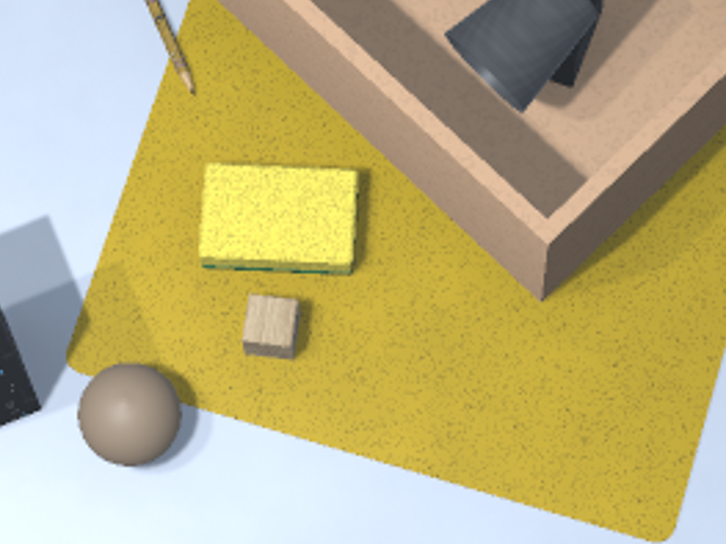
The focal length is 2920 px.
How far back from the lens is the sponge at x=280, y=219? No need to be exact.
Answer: 1.9 meters.
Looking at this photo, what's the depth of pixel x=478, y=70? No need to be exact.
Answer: 1.9 meters.
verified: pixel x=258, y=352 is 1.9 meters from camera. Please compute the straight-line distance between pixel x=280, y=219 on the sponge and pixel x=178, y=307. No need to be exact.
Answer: 0.1 meters.
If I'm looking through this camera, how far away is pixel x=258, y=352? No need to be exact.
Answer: 1.9 meters.
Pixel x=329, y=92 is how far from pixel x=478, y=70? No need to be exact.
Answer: 0.1 meters.
